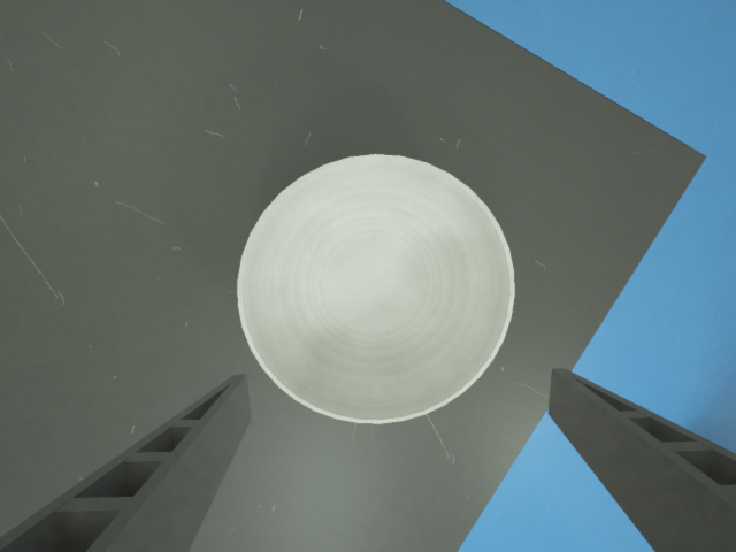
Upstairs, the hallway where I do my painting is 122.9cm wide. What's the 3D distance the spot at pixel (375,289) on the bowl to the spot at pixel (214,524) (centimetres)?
about 26.8cm
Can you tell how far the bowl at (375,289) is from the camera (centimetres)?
about 28.6cm
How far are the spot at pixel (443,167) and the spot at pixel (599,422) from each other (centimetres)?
about 21.7cm
